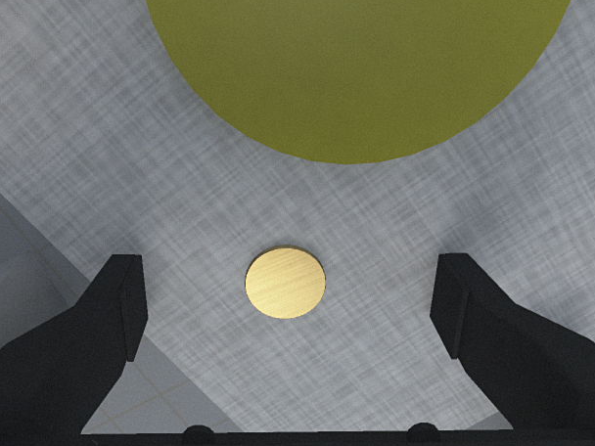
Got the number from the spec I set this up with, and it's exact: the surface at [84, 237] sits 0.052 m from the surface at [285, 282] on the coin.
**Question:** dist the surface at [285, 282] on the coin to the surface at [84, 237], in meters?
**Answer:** 0.052

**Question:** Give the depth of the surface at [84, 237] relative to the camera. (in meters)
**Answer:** 0.129

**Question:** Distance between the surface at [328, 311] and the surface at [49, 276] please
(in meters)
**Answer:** 0.074

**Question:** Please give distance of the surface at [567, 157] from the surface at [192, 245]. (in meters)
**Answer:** 0.094

